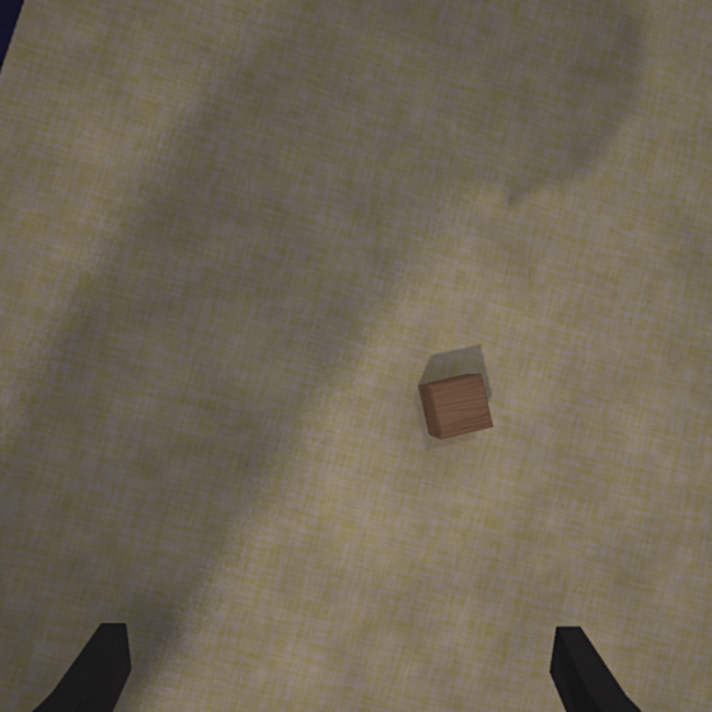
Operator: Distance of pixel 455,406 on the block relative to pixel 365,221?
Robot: approx. 144 mm
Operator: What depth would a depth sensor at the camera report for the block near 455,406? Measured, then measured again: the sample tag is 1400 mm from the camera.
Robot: approx. 366 mm
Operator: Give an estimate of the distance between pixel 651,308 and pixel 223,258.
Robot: approx. 312 mm
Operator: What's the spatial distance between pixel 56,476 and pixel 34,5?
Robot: approx. 316 mm
